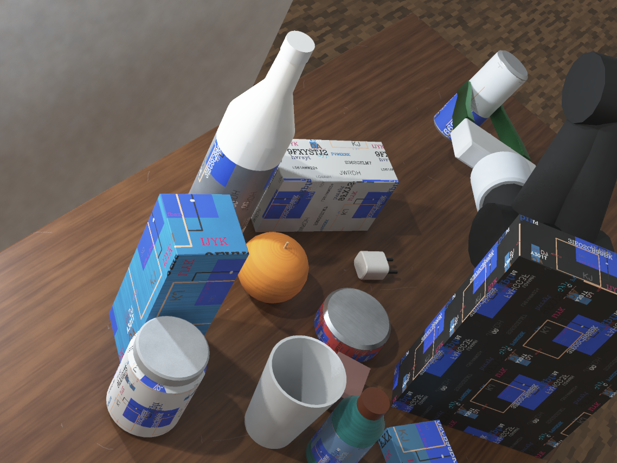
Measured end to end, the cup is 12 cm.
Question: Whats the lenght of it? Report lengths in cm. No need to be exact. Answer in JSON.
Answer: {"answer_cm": 12}

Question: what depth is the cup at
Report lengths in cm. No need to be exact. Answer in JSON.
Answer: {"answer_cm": 106}

